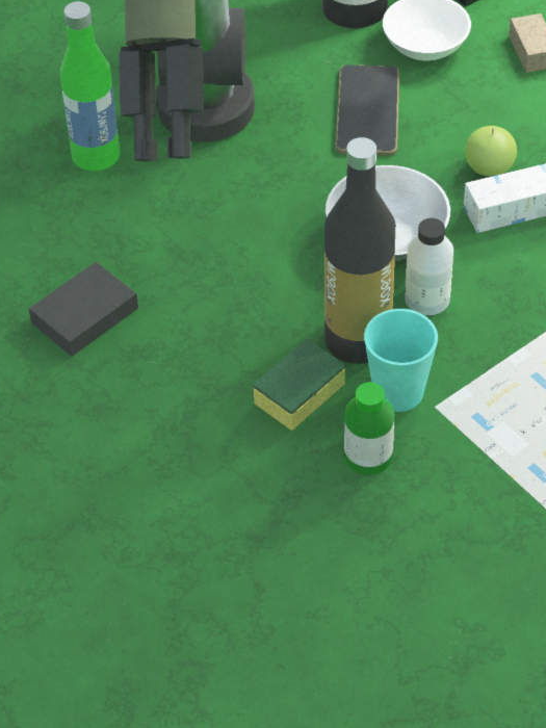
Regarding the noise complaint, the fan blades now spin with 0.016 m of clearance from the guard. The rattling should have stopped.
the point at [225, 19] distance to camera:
2.24 m
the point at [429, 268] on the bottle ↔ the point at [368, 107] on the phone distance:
0.35 m
